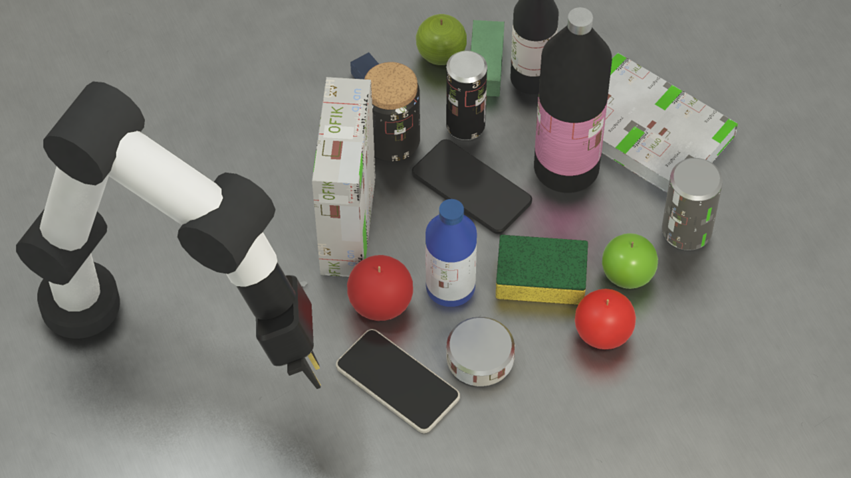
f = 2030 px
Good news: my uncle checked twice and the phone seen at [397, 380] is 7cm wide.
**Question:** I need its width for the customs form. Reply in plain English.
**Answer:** 7cm wide.

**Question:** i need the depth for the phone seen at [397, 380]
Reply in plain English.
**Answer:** 241cm.

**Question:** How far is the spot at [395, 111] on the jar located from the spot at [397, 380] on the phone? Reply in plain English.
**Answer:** It comes to 34cm.

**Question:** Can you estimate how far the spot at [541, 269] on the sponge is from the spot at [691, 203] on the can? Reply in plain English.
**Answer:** Straight line: 20cm.

